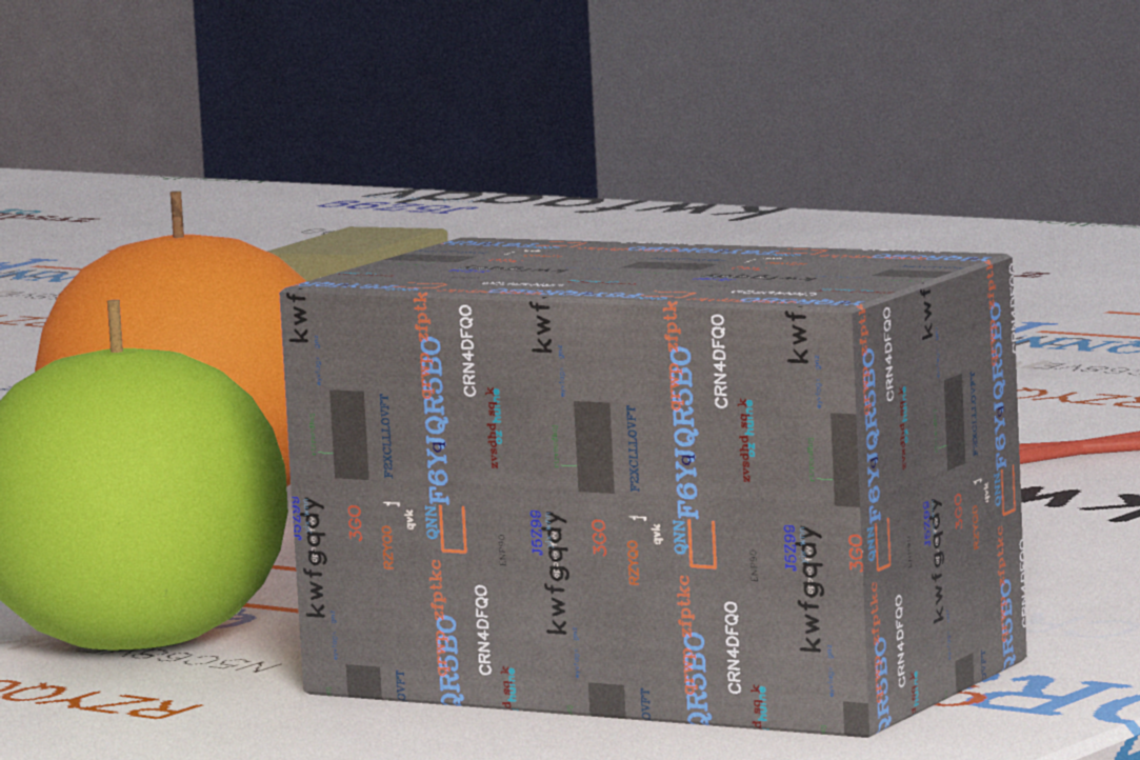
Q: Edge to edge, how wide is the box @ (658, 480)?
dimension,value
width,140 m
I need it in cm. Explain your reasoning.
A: 140 m can't be right, so I'll go by the picture.
Depth: about 103.6 cm
Edges: (290, 476), (1021, 498)
Span in the image = sqrt((1021 - 290)^2 + (498 - 476)^2) = 731 px
Focal length: about 5550 px
Real span = depth * span in the image / focal length = 103.6 * 731 / 5550 = 13.6 cm
